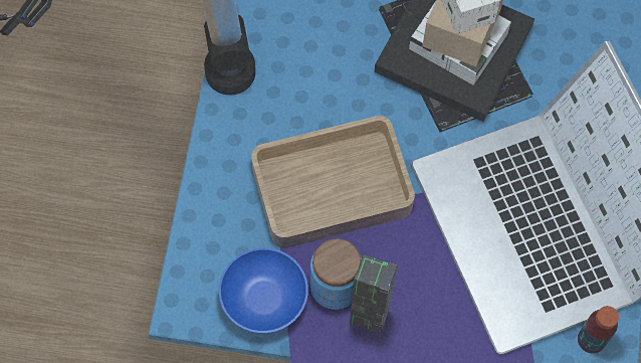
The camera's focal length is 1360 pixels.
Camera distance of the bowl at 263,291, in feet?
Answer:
Close to 6.6 ft.
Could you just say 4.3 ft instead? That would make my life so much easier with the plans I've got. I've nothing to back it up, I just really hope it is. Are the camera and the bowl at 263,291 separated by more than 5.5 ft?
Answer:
yes
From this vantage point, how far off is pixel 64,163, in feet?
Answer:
Close to 10.1 ft.
